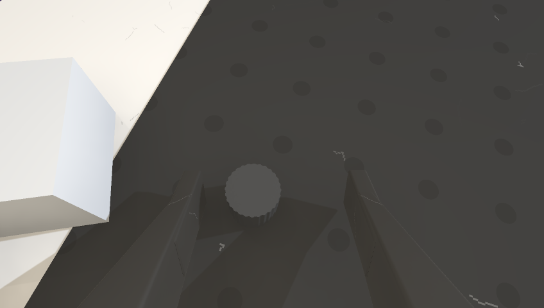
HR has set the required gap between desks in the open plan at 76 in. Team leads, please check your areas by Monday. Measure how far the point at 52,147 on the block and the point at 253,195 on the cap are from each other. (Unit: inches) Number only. 2.8
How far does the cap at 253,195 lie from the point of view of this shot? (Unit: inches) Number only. 4.7
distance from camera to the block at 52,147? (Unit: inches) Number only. 4
